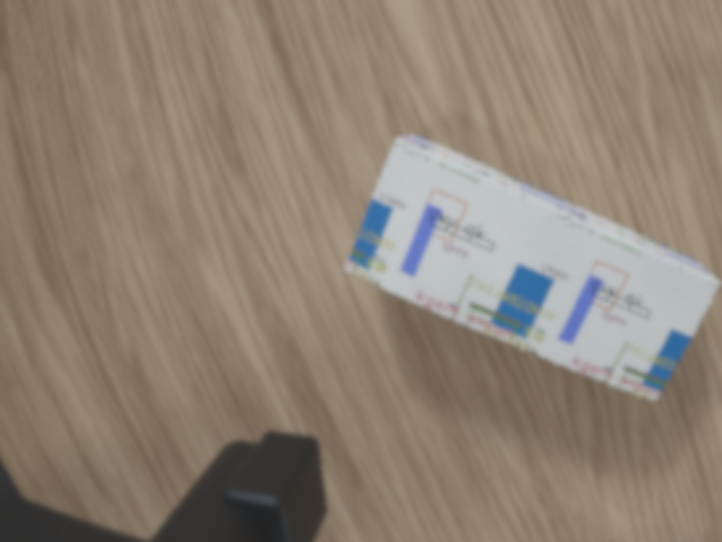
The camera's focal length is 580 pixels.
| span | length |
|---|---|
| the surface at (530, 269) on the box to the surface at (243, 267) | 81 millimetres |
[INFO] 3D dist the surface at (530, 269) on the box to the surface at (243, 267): 81 millimetres
